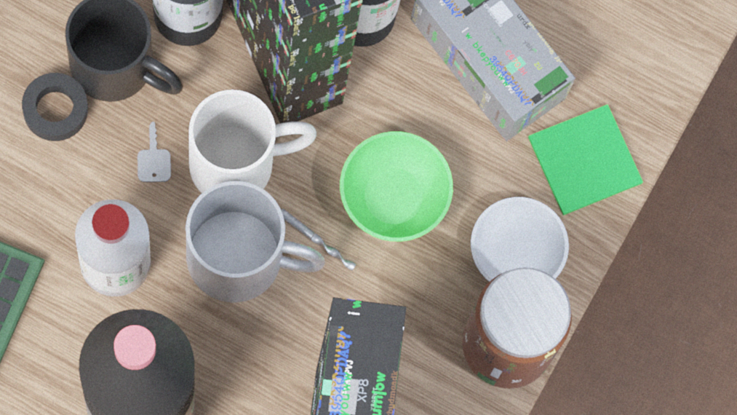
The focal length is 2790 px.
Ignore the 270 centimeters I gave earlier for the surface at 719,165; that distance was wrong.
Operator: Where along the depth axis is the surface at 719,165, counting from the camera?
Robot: The camera sees the surface at 719,165 at a depth of 312 centimeters.
